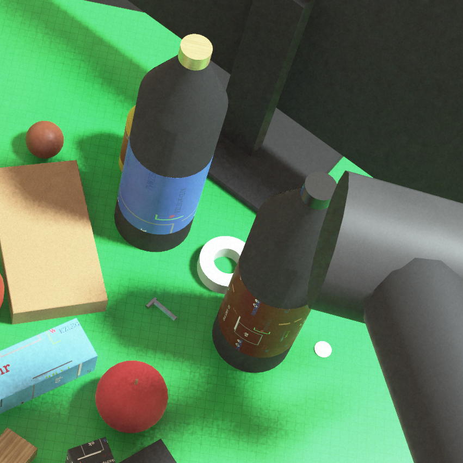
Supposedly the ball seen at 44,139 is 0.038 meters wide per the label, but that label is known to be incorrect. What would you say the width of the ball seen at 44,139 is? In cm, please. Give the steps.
Depth ≈ 134.6 cm
Opposite edges: (31, 126), (58, 153)
Span in pixels = √((58 − 31)² + (153 − 126)²) = 38 px
Focal length ≈ 1200 px
True span = depth × span in pixels ÷ focal length = 134.6 × 38 ÷ 1200 = 4.3 cm
